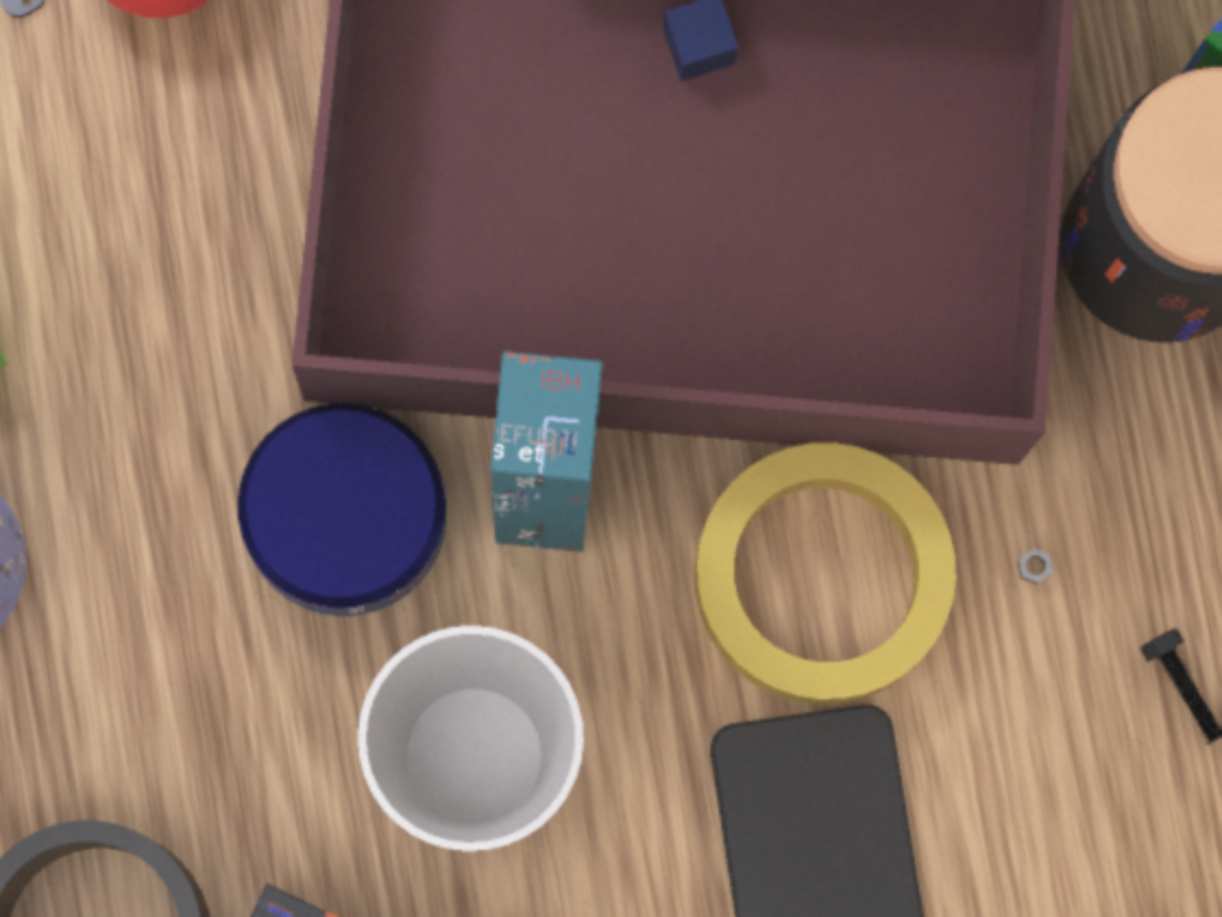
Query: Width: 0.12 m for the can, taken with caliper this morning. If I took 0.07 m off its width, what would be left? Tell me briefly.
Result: It works out to 0.05 m.
